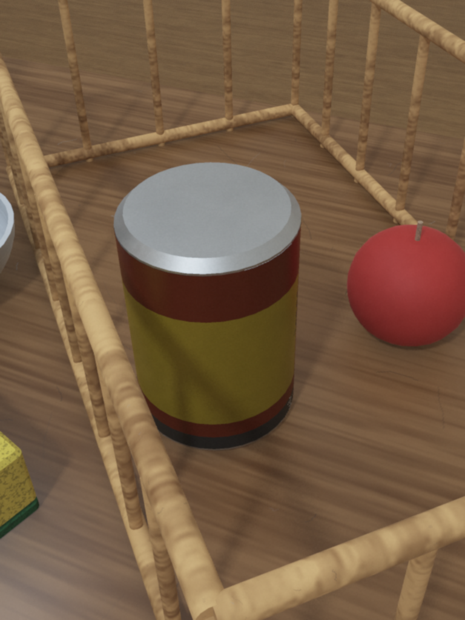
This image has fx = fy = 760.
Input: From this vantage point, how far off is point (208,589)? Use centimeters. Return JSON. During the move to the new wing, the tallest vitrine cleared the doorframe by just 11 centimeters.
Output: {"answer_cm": 16.1}
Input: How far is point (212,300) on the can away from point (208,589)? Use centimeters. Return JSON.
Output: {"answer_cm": 13.5}
